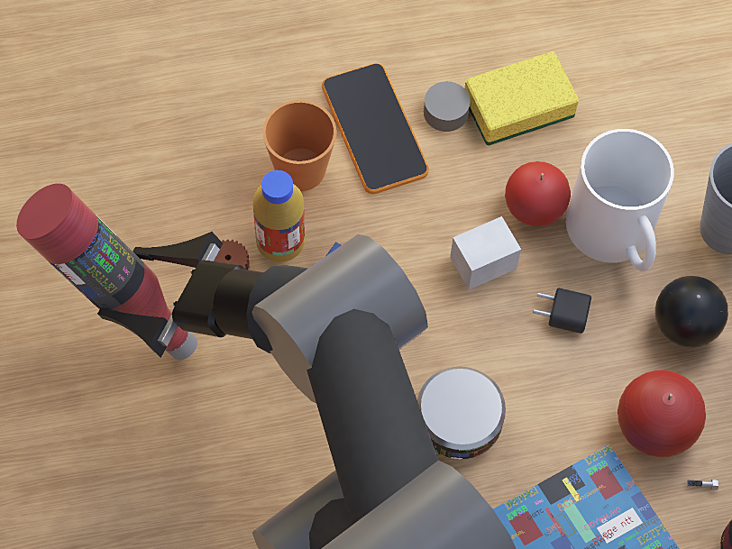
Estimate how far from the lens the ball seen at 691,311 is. 1.6m
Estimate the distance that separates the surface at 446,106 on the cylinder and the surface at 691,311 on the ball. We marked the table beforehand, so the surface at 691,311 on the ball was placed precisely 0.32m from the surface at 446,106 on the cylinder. 0.32m
